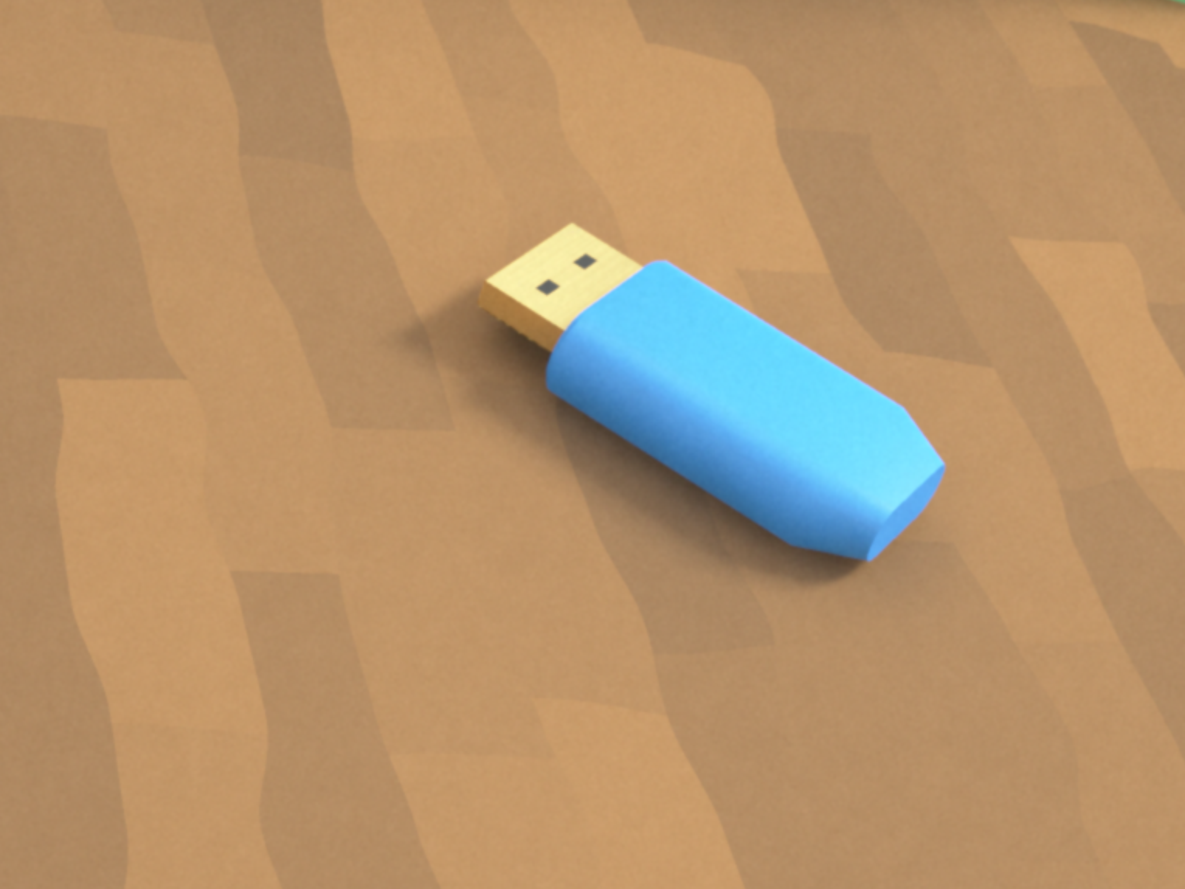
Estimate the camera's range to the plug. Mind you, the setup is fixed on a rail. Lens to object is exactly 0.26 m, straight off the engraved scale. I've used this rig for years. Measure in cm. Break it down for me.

Distance from the camera ~ 26.0 cm (as stated)
So the depth is 26.0 cm.
